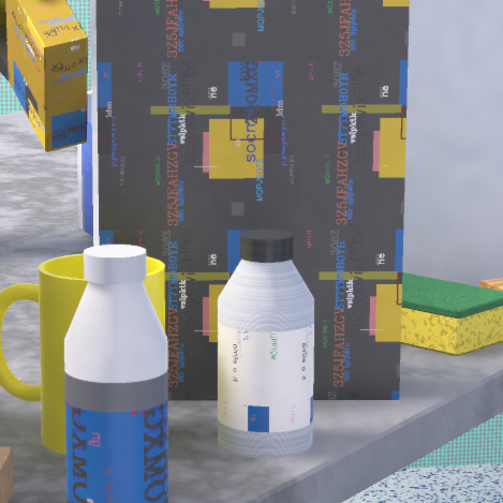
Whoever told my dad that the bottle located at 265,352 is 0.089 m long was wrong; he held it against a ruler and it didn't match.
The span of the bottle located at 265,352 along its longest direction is 0.128 m.
